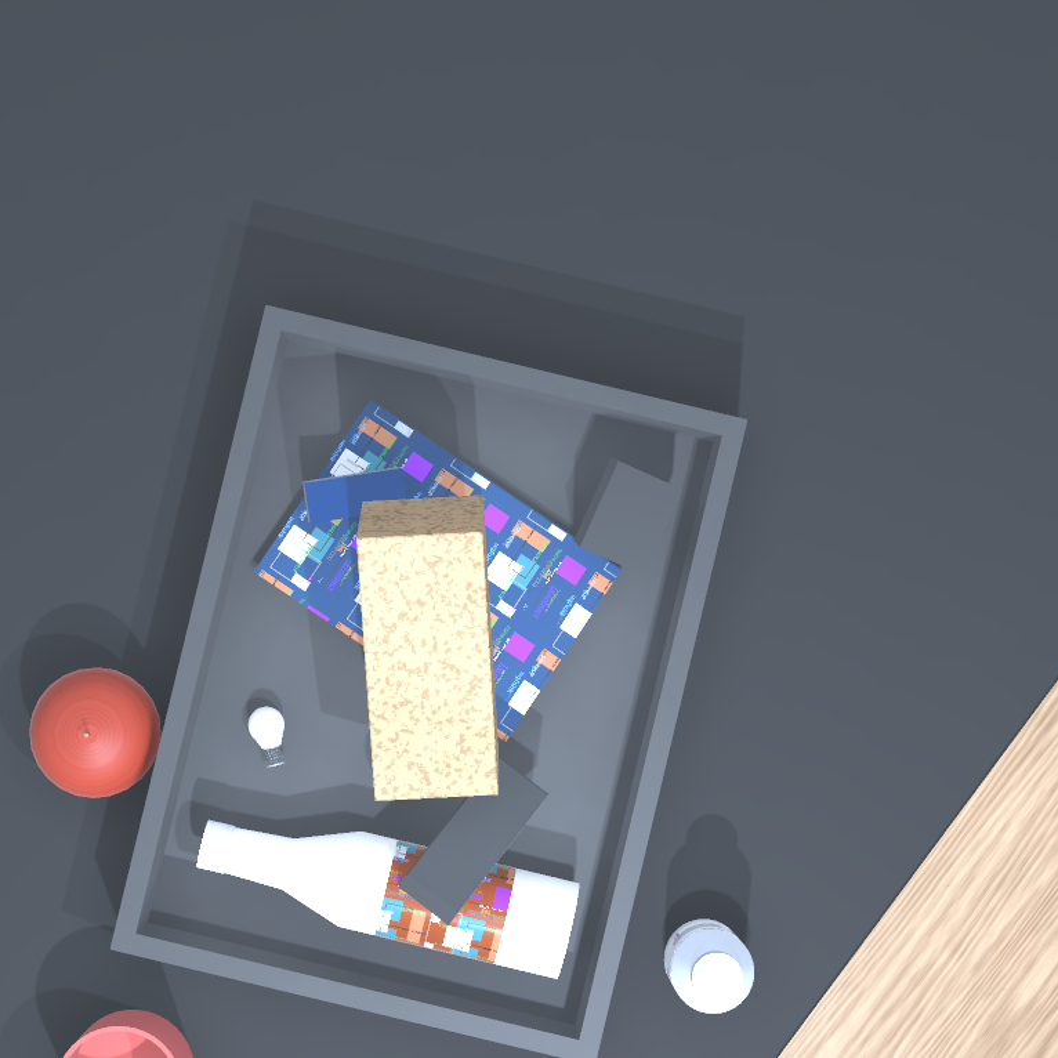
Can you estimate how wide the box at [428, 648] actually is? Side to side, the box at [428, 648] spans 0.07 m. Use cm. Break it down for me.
Physical span: about 7.0 cm (given)
No estimate is needed, so the answer is 7.0 cm.
